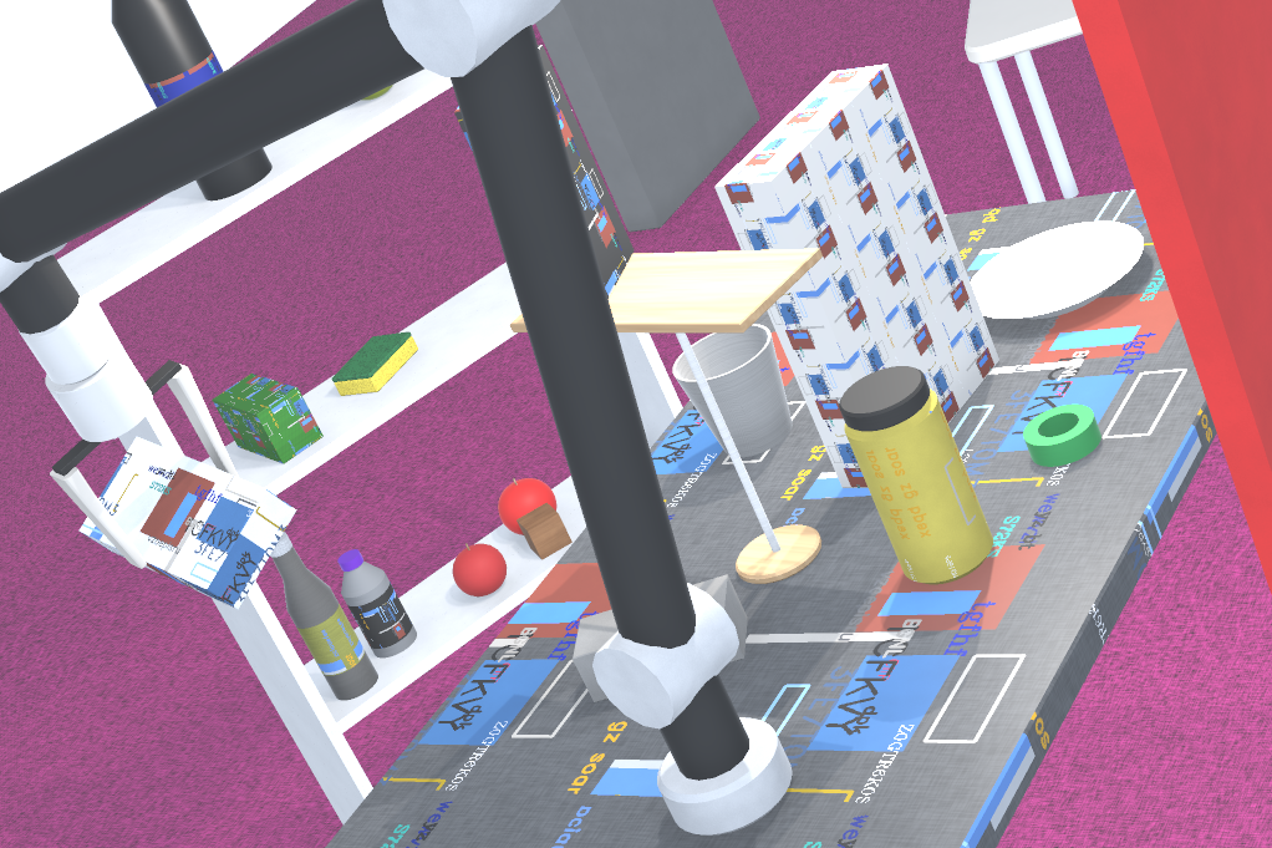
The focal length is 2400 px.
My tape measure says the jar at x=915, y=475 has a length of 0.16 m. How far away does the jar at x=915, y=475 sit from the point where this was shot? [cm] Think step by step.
Actual span = 16.0 cm (from the question)
Edge pixels: (874, 373), (956, 579)
Span in the image = √((956 − 874)² + (579 − 373)²) = 222 px
Distance = focal length × actual span / span in the image = 2400 × 16.0 / 222 = 173.0 cm
